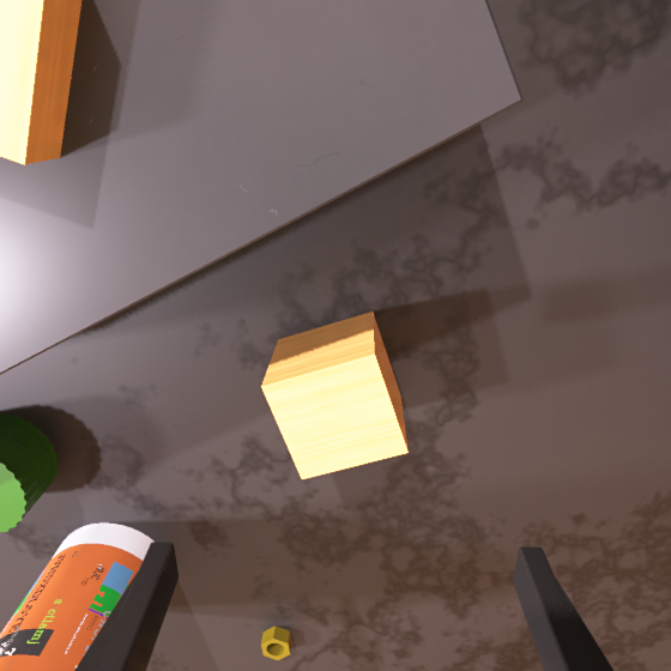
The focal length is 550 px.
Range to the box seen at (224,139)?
15.1 centimetres
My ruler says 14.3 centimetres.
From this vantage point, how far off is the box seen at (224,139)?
14.3 centimetres
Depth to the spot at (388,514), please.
27.5 centimetres
